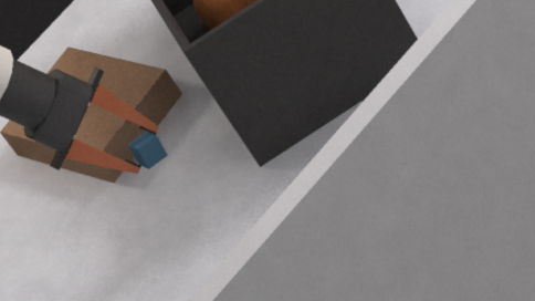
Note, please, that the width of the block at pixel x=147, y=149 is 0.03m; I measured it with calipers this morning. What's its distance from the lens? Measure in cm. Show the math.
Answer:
True size = 3.0 cm (from the question)
Endpoints: (136, 158), (159, 141)
Size in the image = √((159 - 136)² + (158 - 141)²) = 29 px
Focal length ≈ 2360 px
Distance = focal length · true size / size in the image = 2360 · 3.0 / 29 = 244.1 cm
